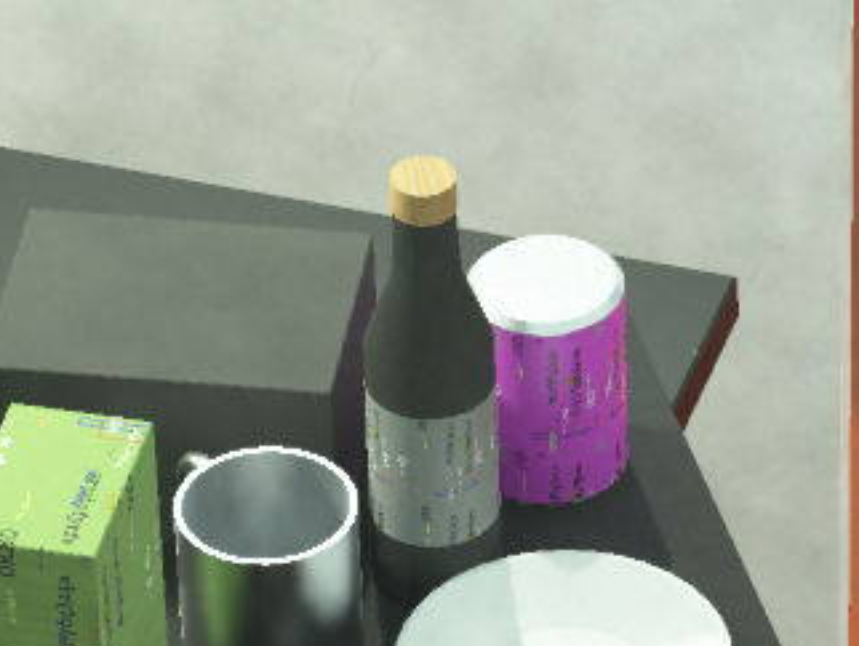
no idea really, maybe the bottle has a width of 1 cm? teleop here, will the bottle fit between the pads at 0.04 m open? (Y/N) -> N
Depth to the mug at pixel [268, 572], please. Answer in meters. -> 3.74 m
